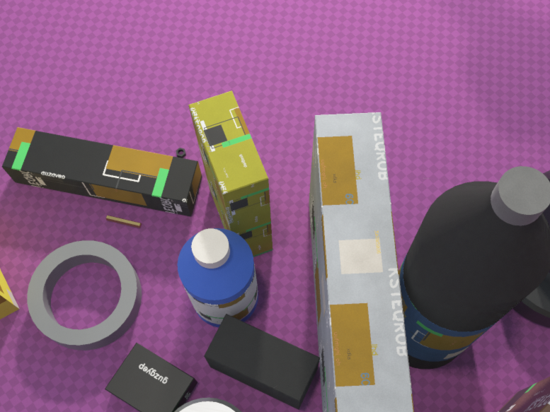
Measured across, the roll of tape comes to 10.5 cm.
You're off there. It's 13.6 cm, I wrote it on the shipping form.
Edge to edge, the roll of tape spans 13.6 cm.
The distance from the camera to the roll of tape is 88 cm.
